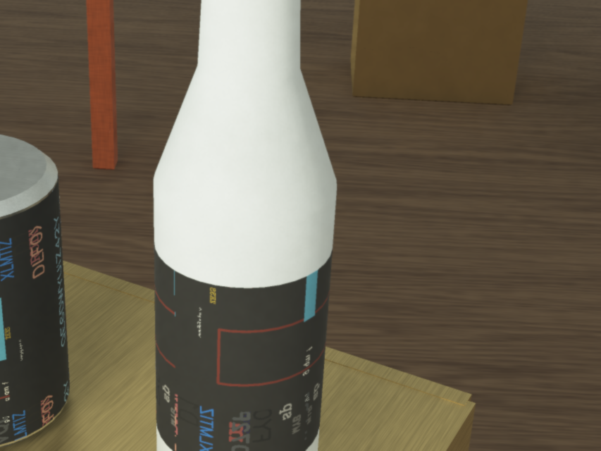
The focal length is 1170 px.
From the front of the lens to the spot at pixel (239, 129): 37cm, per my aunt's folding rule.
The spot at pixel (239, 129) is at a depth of 37cm.
